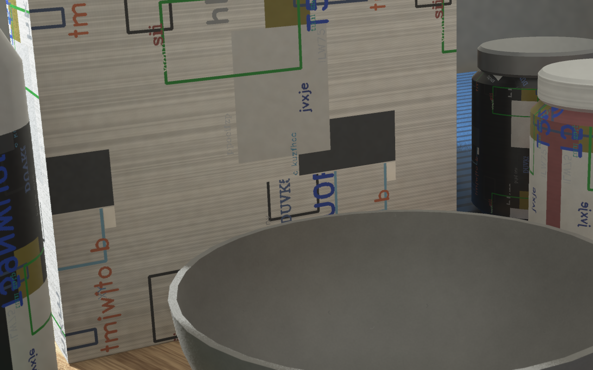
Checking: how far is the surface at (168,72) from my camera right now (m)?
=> 0.437
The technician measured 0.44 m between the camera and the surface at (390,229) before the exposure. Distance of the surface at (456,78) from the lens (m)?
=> 0.502
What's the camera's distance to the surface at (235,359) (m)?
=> 0.303
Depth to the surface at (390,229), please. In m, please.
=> 0.44
